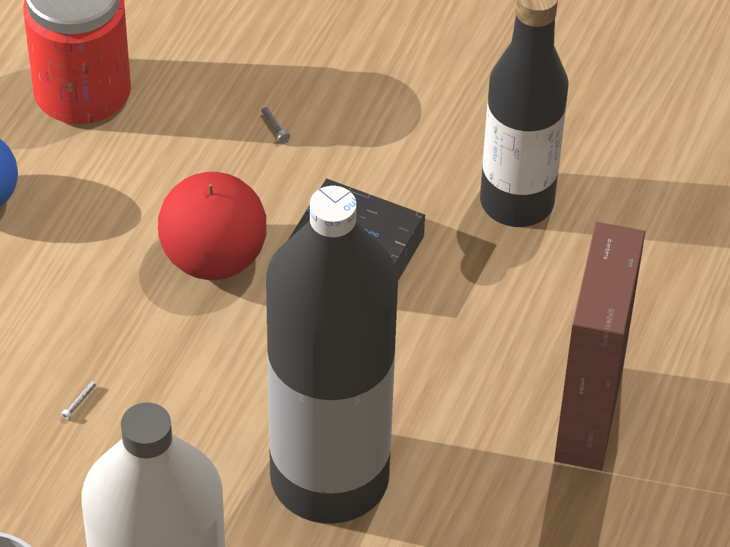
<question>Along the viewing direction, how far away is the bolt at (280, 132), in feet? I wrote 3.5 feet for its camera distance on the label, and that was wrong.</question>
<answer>about 6.9 feet</answer>
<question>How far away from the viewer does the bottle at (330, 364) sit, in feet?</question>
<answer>about 5.6 feet</answer>
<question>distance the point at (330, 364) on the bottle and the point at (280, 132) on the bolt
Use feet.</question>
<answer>about 1.4 feet</answer>
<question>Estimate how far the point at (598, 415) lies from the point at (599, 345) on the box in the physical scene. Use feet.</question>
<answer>about 0.3 feet</answer>
